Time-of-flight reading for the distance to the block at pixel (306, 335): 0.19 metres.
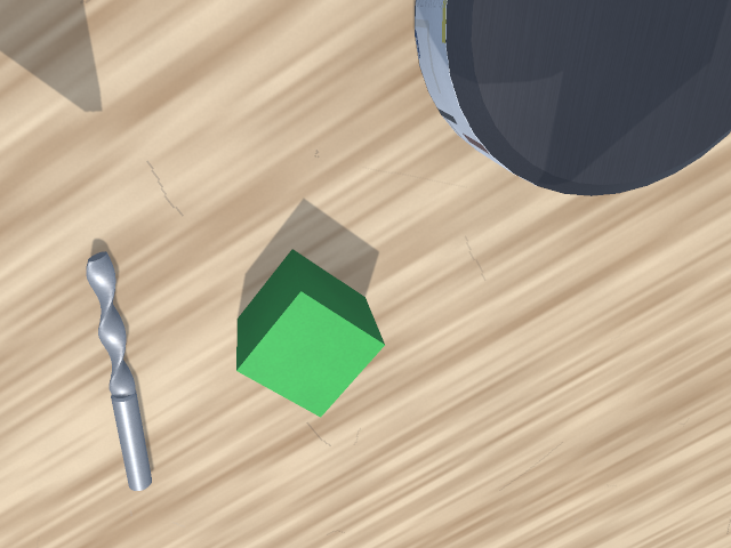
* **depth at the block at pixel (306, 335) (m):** 0.19
